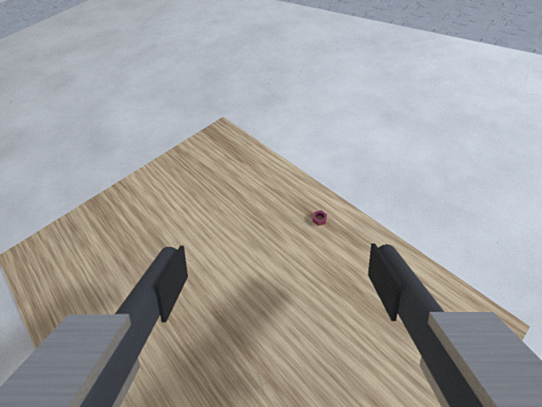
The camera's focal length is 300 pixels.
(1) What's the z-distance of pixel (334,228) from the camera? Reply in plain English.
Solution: Its depth is about 21.7 cm.
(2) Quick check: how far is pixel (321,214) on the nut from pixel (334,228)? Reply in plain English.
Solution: My estimate is 1.4 cm.
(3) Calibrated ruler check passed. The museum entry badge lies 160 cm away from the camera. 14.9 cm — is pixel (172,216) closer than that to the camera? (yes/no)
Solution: no
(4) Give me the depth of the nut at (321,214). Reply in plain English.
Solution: The nut at (321,214) sits about 22.2 cm away.
